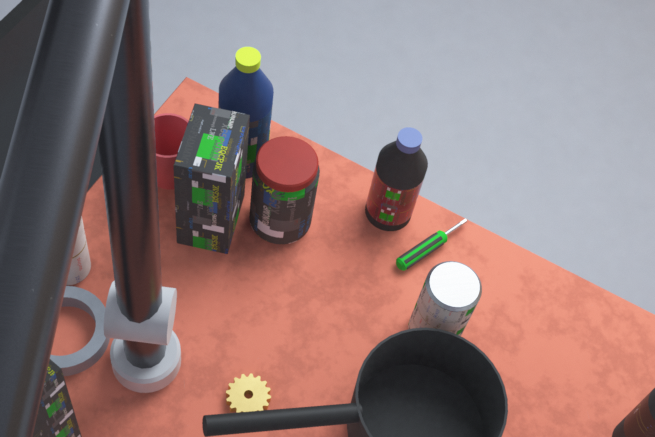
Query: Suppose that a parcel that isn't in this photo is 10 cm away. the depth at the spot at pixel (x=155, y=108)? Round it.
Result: Roughly 220 cm
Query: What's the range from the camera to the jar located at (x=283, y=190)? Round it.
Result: Roughly 116 cm
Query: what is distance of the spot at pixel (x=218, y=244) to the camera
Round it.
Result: Roughly 124 cm
